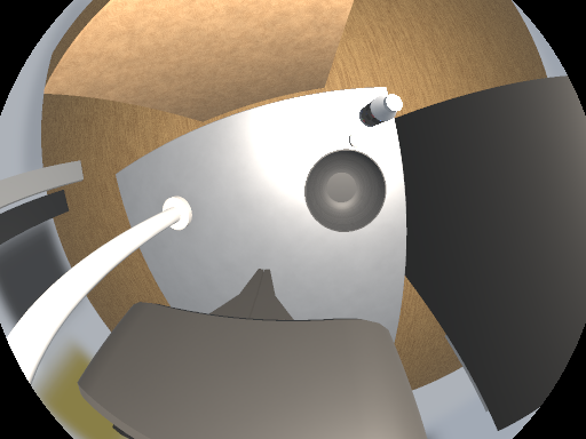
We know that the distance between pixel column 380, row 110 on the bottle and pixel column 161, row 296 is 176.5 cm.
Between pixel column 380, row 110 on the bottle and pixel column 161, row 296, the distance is 176.5 cm.
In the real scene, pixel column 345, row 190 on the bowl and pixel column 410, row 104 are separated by 88.6 cm, point to point.
